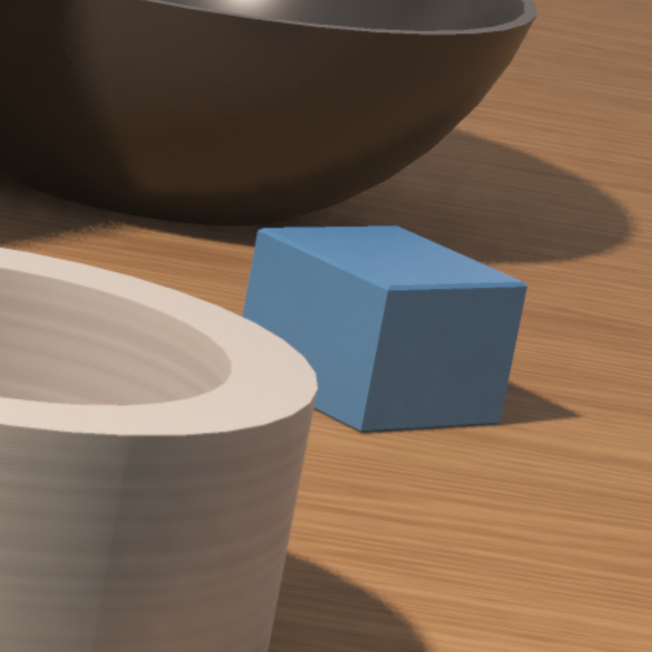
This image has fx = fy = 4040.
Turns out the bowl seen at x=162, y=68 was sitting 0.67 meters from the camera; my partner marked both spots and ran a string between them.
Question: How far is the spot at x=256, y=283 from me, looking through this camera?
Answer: Roughly 0.617 meters

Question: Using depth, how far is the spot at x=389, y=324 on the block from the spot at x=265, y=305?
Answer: Roughly 0.027 meters

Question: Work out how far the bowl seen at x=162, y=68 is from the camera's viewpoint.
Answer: 0.67 meters

